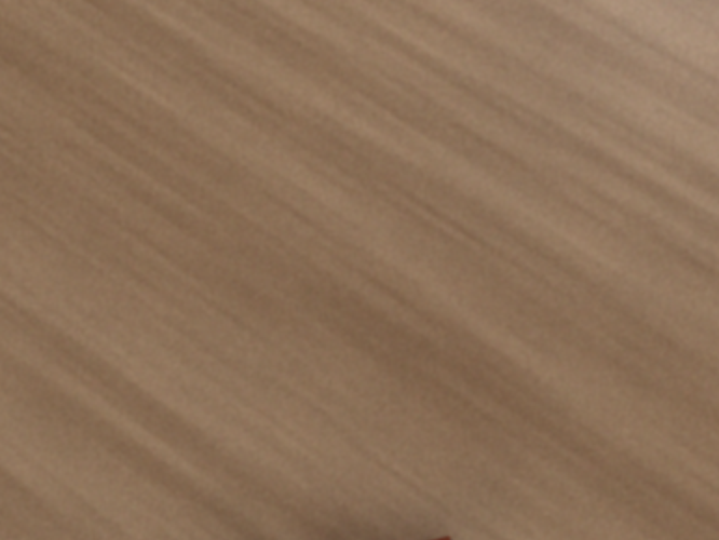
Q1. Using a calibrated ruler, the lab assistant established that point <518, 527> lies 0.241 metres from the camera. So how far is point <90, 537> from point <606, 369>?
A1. around 0.173 metres

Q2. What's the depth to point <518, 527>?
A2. 0.241 metres

